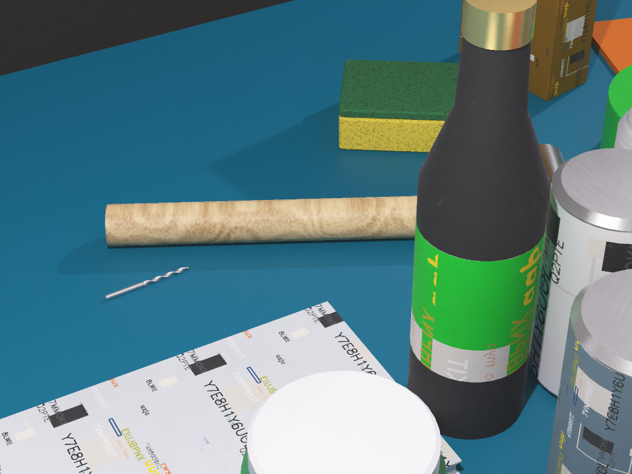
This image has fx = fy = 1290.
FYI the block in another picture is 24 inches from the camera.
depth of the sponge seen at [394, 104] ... 33 inches.
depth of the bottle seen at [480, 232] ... 22 inches.
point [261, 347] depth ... 27 inches.
